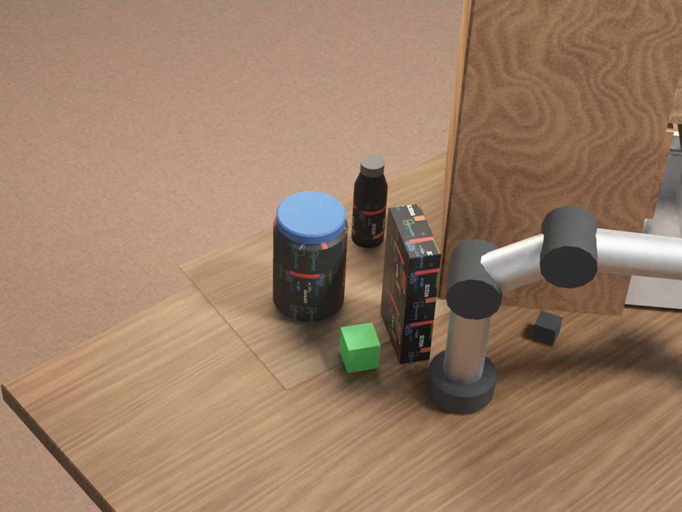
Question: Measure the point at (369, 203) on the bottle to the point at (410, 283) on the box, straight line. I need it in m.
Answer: 0.21

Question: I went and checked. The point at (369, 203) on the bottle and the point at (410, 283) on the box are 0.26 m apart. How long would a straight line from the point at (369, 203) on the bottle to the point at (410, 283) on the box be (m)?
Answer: 0.26

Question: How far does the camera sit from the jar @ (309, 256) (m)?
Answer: 2

